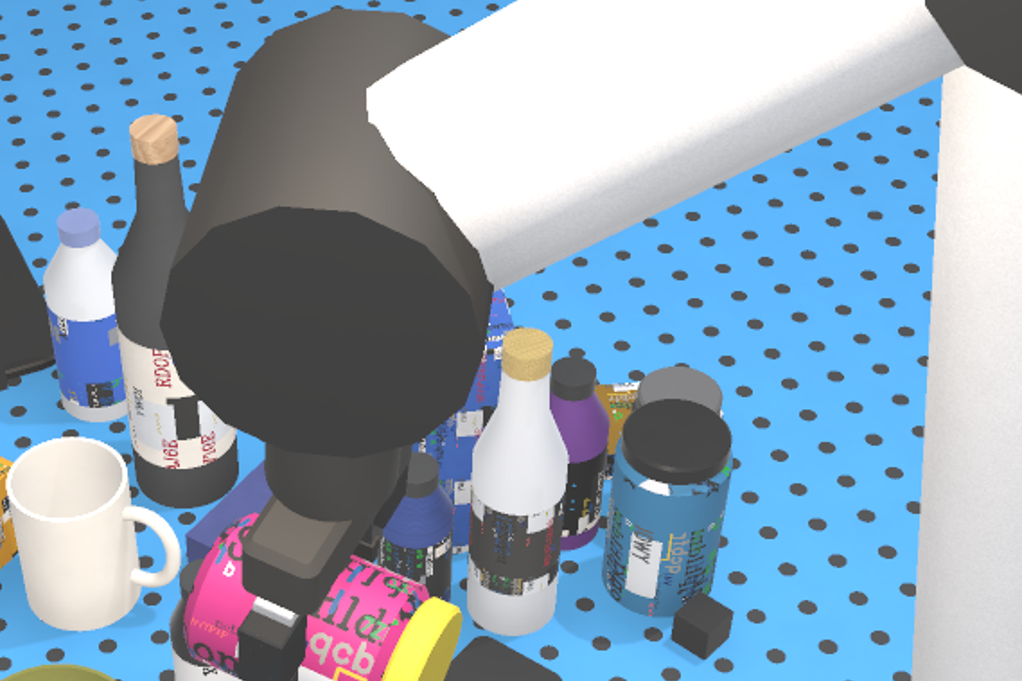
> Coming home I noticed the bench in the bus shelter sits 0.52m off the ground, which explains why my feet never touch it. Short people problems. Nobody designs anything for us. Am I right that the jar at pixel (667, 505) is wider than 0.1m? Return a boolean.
false
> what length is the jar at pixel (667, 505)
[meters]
0.15
